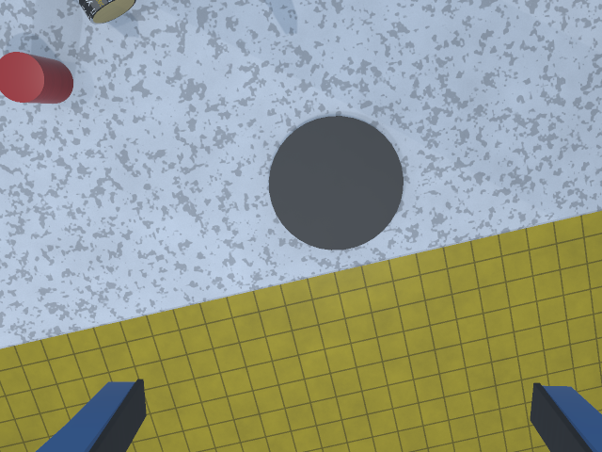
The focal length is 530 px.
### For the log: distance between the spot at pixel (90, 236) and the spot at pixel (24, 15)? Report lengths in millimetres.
156 millimetres

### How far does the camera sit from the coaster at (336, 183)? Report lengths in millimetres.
378 millimetres

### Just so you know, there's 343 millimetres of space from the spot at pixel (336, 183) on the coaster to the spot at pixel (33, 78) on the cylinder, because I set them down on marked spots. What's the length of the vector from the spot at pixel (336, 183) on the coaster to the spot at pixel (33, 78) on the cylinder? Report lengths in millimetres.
343 millimetres

